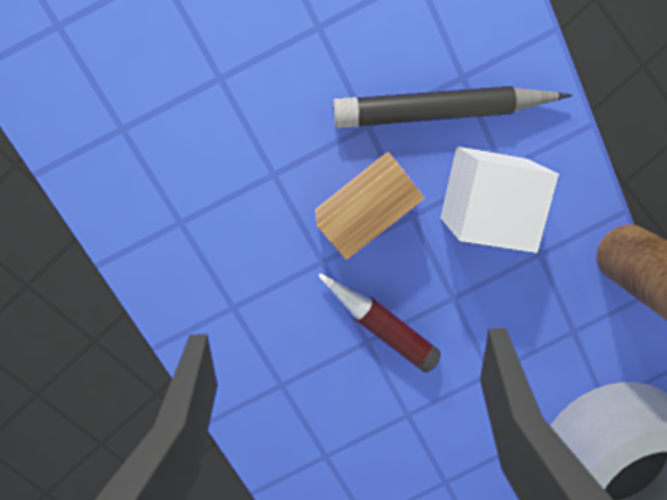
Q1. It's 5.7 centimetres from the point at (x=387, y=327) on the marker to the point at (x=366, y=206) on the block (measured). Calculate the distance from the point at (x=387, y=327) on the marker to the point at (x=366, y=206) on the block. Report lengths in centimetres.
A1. The 3D distance between the point at (x=387, y=327) on the marker and the point at (x=366, y=206) on the block comes to 5.7 centimetres.

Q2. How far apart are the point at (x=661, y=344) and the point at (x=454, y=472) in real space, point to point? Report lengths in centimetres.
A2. Measured in 3D, the distance from the point at (x=661, y=344) to the point at (x=454, y=472) is 11.2 centimetres.

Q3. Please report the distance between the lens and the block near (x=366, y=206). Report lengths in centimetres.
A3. The depth of the block near (x=366, y=206) is 21.2 centimetres.

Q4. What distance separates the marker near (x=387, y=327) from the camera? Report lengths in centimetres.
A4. Measured from the camera, the marker near (x=387, y=327) is 24.2 centimetres away.

